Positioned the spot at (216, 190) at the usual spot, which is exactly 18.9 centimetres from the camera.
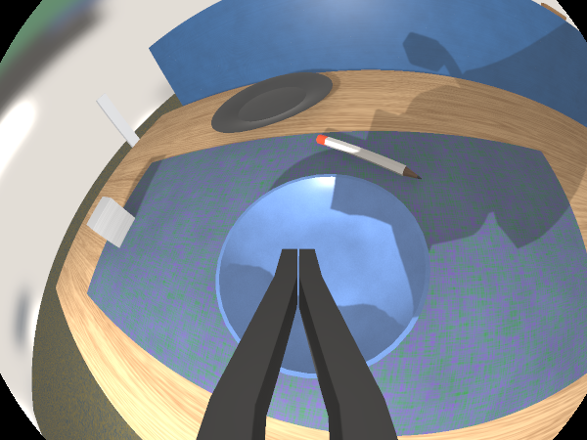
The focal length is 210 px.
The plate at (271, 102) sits 26 centimetres from the camera.
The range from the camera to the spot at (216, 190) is 18.9 centimetres.
